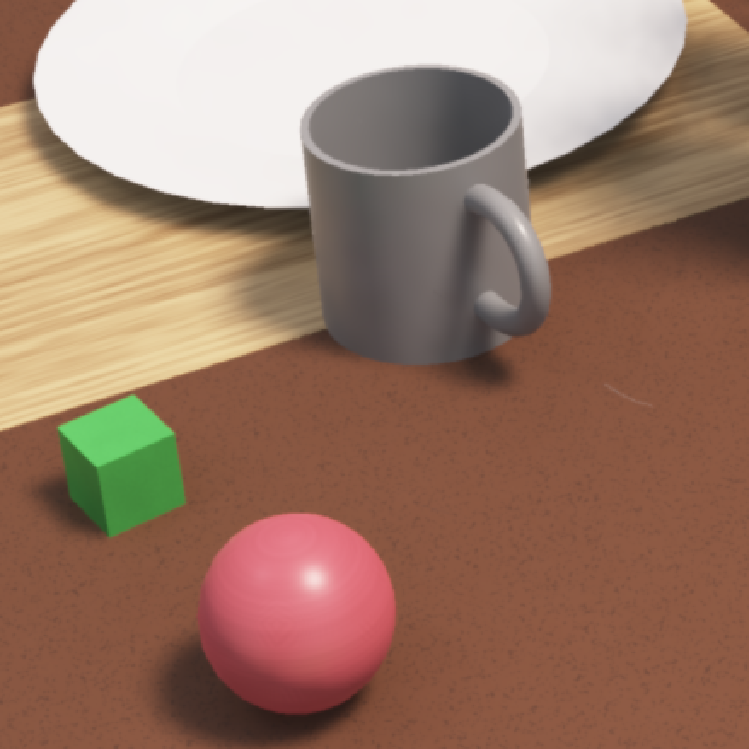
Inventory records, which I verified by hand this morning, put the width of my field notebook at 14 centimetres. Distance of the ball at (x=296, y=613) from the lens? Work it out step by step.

Real span ≈ 5.6 cm
Endpoints: (226, 683), (367, 542)
Apparent span = √((367 - 226)² + (683 - 542)²) = 199 px
Focal length ≈ 2840 px
Depth = focal length × real span / apparent span = 2840 × 5.6 / 199 = 79.9 cm
